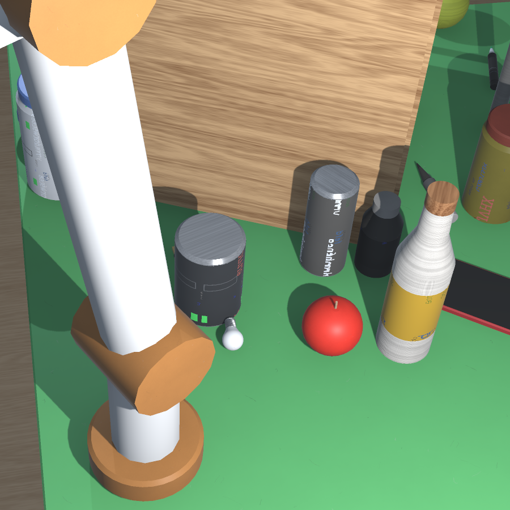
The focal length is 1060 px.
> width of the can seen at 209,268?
7 cm or so.
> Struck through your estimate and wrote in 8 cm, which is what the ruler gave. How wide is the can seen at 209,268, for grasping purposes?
It's 8 cm, as stated.
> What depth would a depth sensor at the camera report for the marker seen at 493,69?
Depth: 165 cm.
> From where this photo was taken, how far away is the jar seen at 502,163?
It's 135 cm away.
